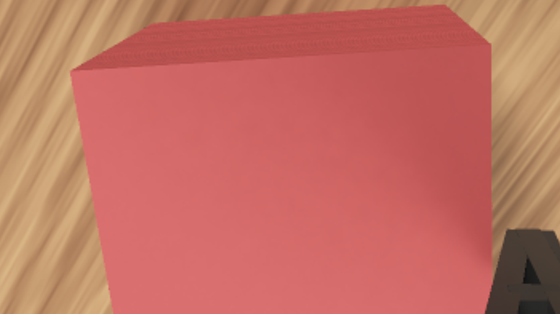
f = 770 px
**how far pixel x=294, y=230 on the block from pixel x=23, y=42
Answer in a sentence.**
The distance is about 7.3 cm.

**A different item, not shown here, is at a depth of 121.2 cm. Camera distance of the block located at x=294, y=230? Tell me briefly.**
Roughly 10.7 cm from the viewpoint.

